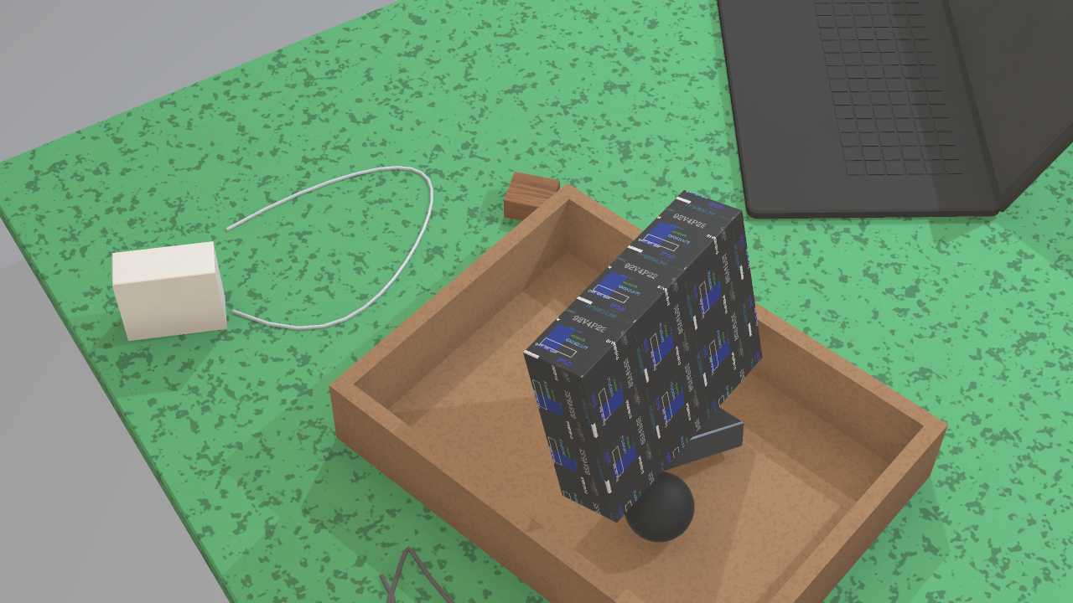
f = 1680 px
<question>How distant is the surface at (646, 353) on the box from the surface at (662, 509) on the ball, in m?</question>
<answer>0.14 m</answer>
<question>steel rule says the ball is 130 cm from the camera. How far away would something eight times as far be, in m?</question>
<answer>10.4 m</answer>
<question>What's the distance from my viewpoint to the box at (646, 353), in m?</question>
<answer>1.23 m</answer>
